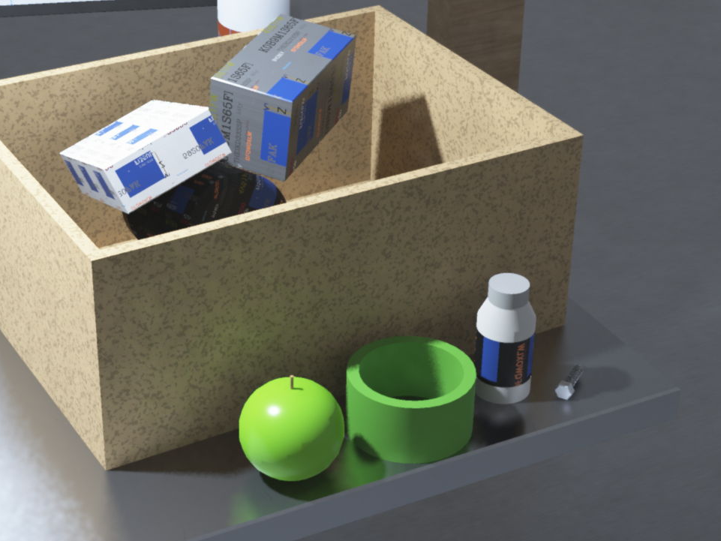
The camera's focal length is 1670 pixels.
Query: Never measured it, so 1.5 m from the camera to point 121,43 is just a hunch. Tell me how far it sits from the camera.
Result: 3.8 m
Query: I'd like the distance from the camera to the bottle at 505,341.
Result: 1.2 m
